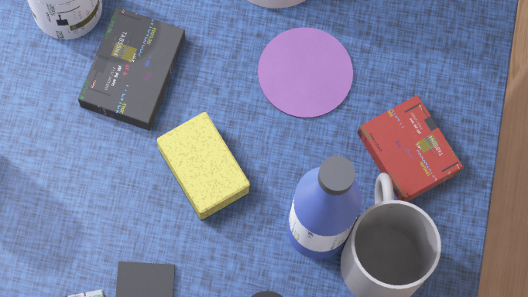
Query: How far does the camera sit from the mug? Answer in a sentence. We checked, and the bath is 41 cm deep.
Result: It's about 127 cm away.
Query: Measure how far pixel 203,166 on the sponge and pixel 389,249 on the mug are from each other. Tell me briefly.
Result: Somewhere around 20 cm.
